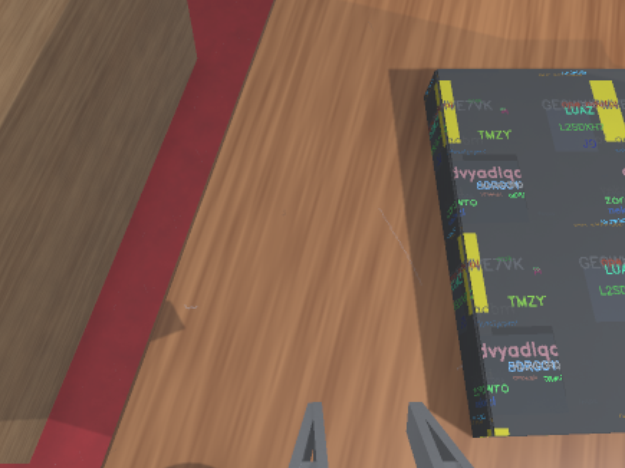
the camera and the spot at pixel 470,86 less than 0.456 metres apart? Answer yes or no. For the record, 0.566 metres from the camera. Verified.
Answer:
no
